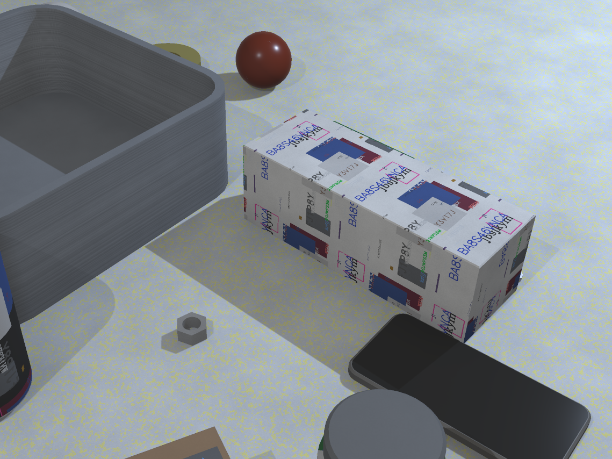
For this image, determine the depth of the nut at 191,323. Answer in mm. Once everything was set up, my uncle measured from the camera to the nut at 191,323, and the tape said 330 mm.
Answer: 330
